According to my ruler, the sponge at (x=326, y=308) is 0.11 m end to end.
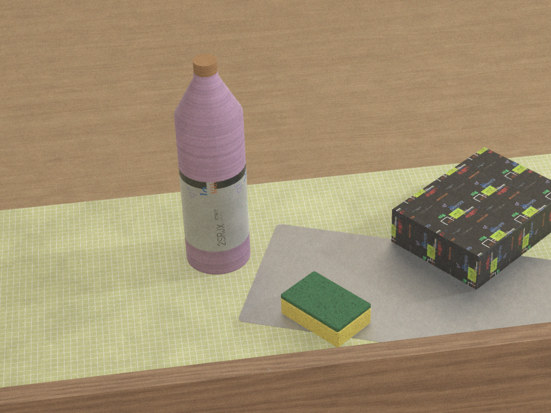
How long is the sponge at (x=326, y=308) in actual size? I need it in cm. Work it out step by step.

Real size ≈ 11.0 cm (your figure)
There's nothing to calculate: the length is 11.0 cm.
